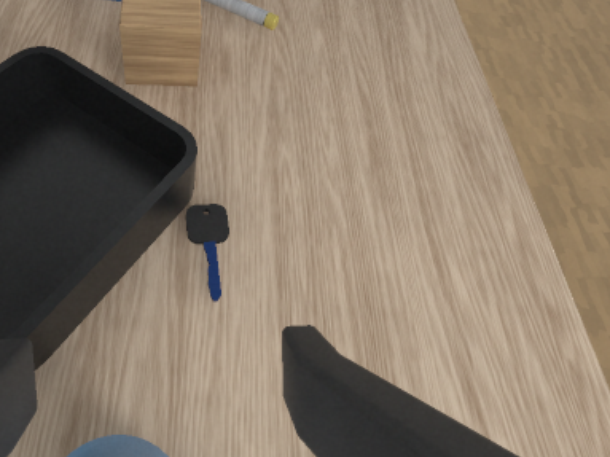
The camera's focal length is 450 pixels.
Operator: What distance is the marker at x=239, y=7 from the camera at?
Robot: 0.34 m.
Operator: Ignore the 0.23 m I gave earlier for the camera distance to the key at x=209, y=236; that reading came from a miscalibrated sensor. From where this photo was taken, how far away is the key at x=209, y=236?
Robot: 0.25 m.
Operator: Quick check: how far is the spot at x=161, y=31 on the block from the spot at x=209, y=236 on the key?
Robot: 0.13 m.
